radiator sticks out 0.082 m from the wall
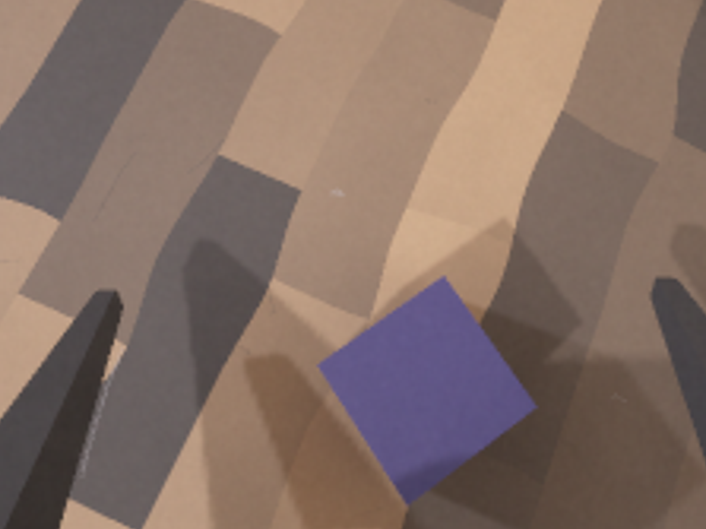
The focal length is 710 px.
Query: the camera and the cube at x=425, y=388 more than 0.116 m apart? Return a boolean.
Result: true
